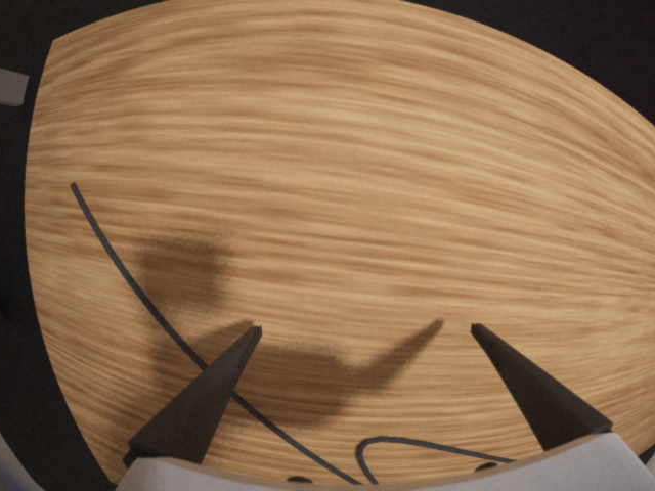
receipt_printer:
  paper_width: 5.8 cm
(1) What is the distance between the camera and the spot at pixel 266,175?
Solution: 13.9 cm.
